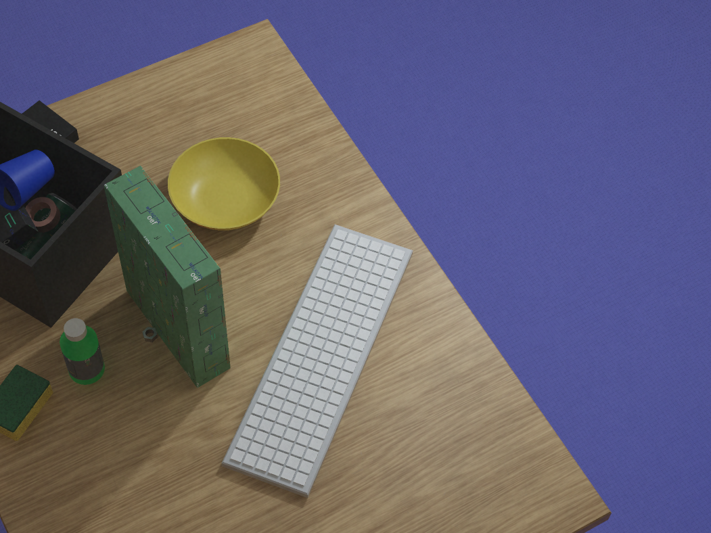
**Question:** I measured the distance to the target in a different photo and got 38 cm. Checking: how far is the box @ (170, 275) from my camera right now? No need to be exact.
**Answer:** Approximately 176 cm.

